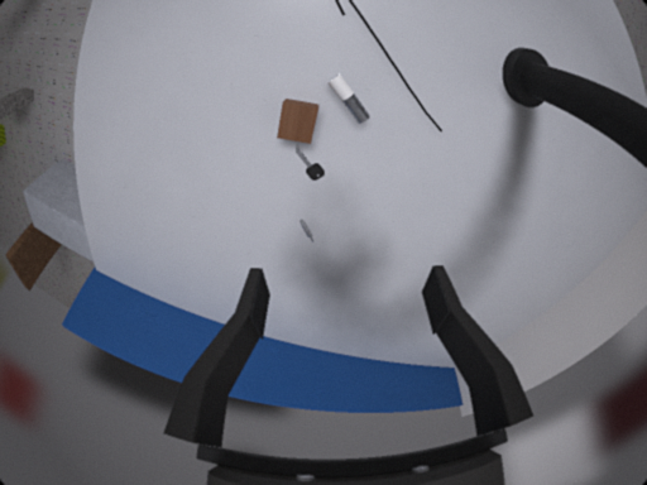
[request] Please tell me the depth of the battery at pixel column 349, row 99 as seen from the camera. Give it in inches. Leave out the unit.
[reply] 10.1
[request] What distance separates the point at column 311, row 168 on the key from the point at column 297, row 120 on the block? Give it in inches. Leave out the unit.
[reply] 3.2
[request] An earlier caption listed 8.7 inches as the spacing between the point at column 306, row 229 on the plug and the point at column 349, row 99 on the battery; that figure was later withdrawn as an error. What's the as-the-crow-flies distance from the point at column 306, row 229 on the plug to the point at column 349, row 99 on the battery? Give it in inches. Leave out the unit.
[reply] 8.4
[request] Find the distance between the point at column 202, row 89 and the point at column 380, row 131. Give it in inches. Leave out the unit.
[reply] 9.5
